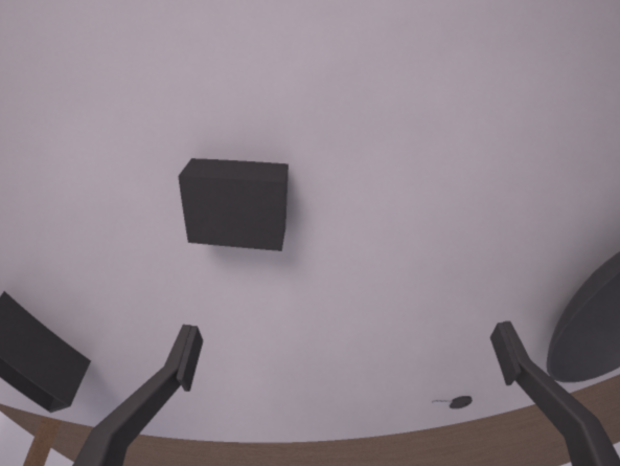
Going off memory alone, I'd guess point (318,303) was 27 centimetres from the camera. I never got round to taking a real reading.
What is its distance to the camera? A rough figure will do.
24 centimetres.
